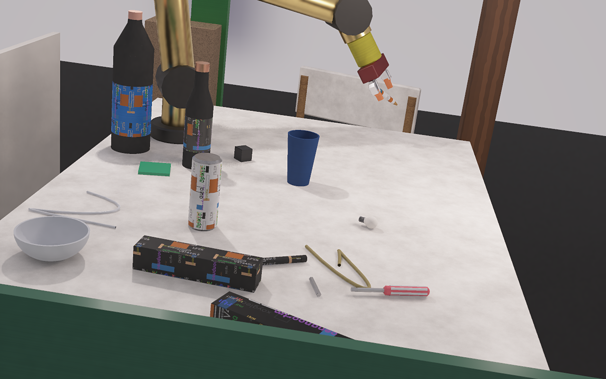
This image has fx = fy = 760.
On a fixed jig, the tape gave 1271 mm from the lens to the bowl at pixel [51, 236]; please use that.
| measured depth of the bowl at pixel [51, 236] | 1271 mm |
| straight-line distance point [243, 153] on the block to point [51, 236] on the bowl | 597 mm |
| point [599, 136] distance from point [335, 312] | 5157 mm |
